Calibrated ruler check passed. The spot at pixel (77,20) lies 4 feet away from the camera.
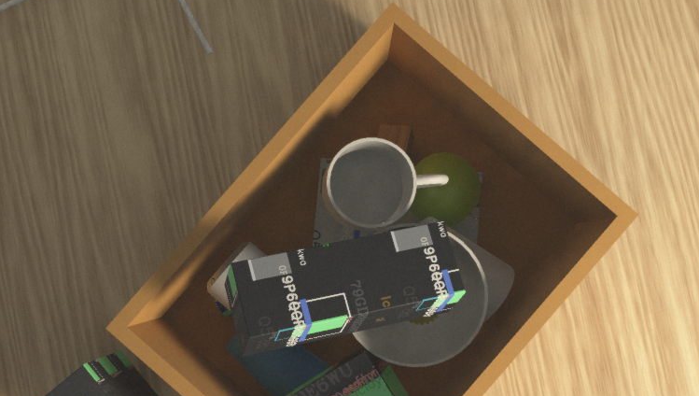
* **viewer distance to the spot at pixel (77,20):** 4 feet
